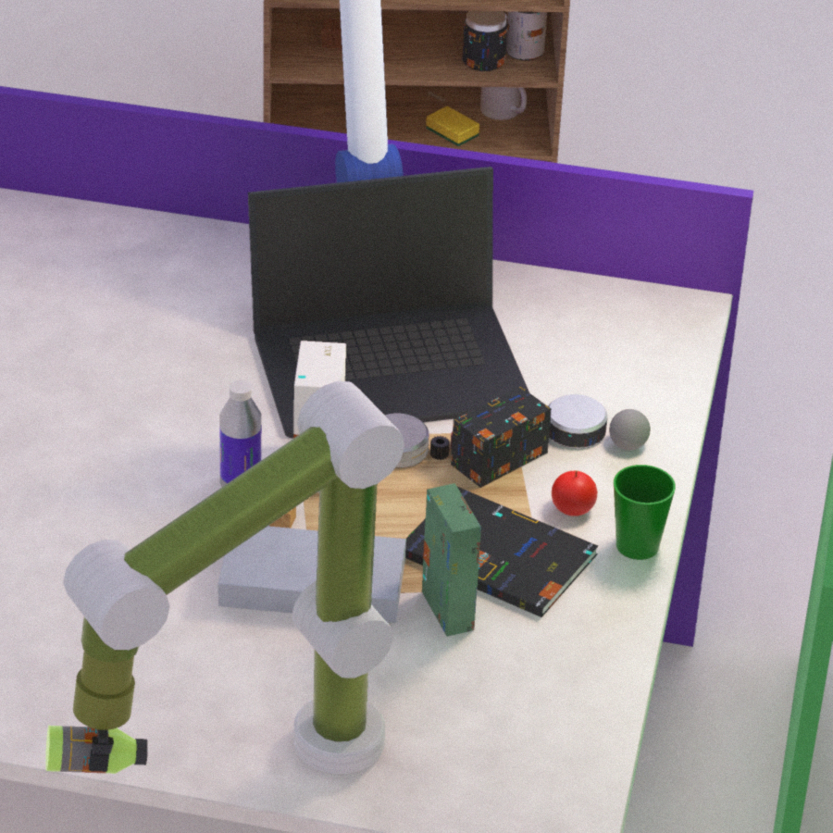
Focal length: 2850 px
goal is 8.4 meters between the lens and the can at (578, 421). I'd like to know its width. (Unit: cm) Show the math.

Distance ≈ 391.1 cm
Edge pixels: (551, 421), (606, 421)
Apparent size = 606 - 551 = 55 px
Real size = distance * apparent size / focal length = 391.1 * 55 / 2850 = 7.5 cm
